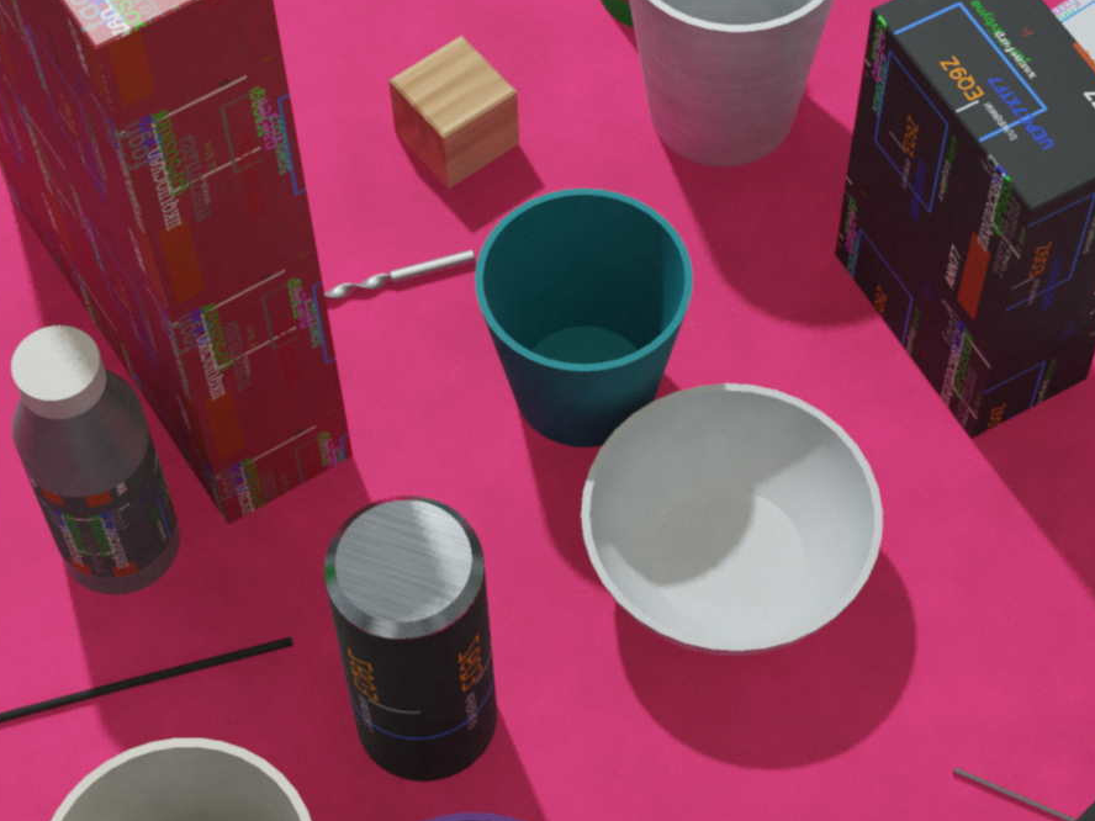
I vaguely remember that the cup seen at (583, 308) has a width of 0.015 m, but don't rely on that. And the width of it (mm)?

About 81mm

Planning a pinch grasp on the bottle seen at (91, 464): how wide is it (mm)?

About 45mm

